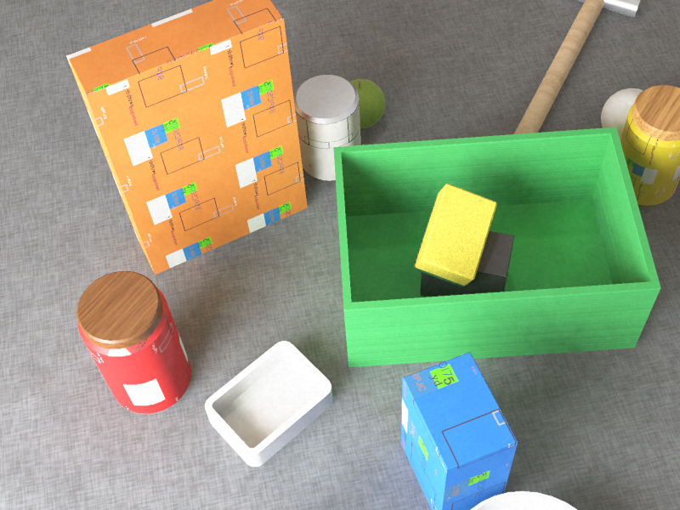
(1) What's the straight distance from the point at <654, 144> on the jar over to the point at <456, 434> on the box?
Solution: 41.5 cm
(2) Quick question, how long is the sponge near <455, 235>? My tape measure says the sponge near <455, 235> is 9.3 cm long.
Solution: 9.3 cm
